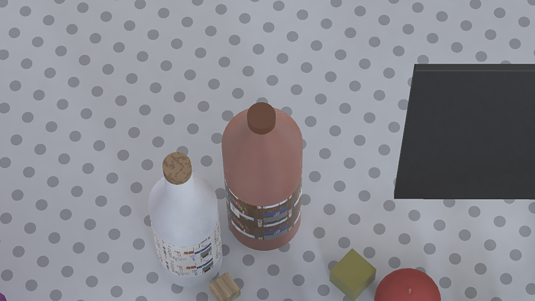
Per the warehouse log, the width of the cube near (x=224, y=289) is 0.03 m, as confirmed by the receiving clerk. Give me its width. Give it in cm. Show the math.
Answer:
Real size: about 3.0 cm (as stated)
There's nothing to calculate: the width is 3.0 cm.
